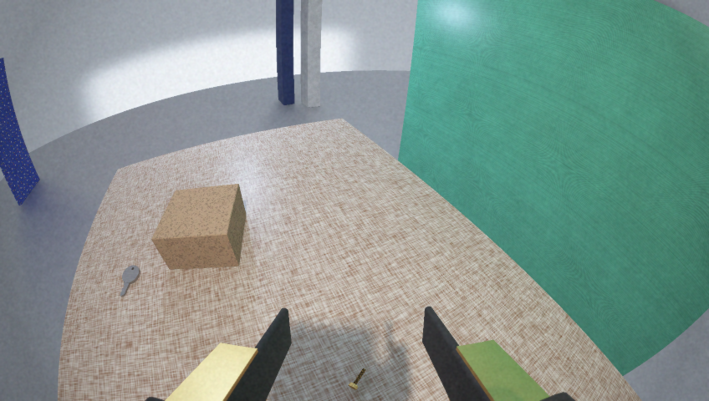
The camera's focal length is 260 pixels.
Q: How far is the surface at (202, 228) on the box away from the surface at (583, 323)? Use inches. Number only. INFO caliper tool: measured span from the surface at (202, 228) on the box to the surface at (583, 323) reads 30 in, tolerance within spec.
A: 30
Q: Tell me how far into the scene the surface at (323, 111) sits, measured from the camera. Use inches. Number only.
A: 124.4
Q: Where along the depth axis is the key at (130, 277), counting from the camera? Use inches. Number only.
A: 10.1
